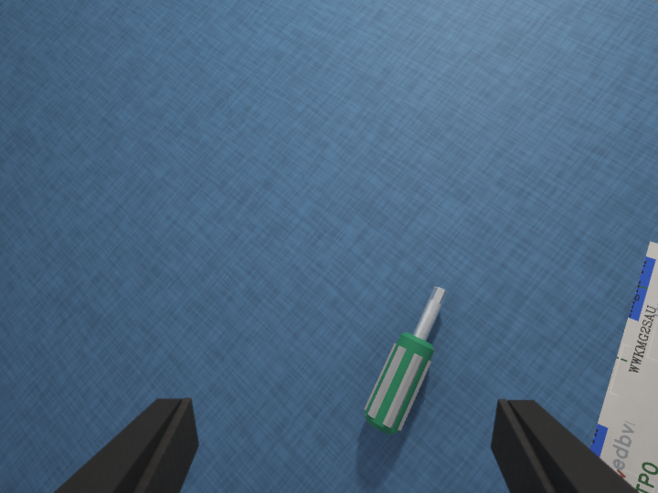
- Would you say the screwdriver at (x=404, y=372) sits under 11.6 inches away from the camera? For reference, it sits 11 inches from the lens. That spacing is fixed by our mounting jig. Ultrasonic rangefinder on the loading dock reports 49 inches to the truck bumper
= Yes.
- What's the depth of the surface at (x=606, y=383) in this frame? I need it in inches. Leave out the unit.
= 10.9
